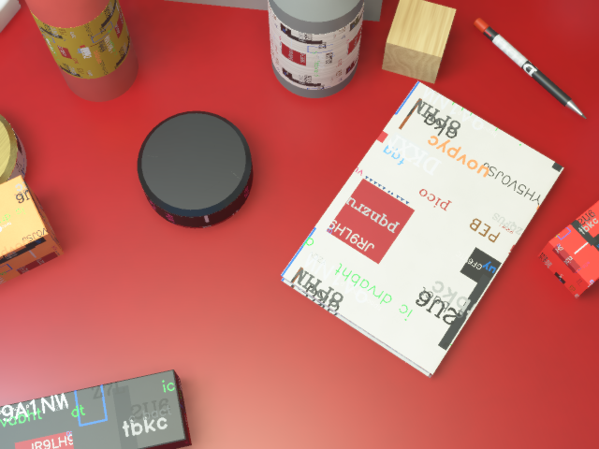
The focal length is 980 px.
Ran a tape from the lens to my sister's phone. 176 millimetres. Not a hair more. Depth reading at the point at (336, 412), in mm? 699
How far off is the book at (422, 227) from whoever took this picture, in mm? 728
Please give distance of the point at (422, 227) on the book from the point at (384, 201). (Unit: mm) 35
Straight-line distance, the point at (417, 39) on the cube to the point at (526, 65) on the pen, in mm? 97
